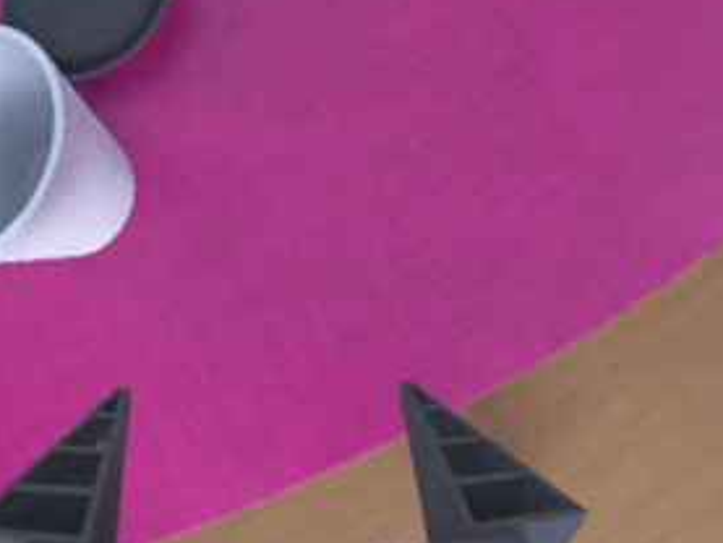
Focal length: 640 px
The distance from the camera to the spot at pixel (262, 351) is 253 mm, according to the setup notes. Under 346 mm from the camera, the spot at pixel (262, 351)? Yes.
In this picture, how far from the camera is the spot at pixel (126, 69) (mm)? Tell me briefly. 263 mm from the camera.
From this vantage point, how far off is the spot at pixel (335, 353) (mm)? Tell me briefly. 252 mm.
